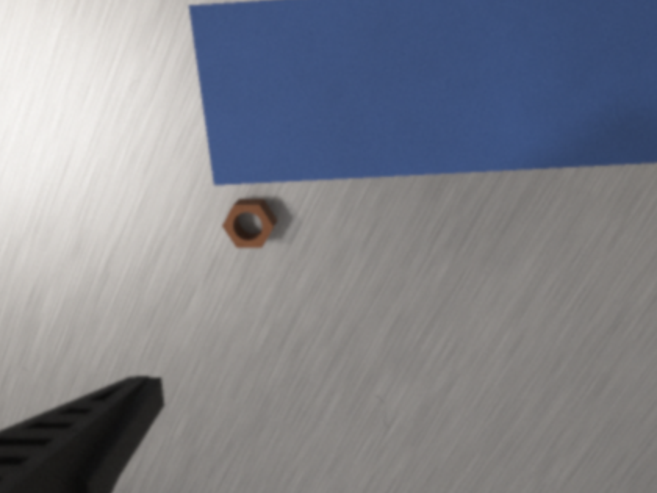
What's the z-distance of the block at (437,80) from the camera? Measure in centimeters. 17.2 centimeters
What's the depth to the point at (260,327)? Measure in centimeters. 26.7 centimeters
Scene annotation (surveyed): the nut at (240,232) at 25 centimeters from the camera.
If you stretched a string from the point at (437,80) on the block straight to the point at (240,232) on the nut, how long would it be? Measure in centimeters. 10.5 centimeters
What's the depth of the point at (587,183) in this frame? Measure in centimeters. 23.3 centimeters
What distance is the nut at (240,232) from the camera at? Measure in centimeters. 25 centimeters
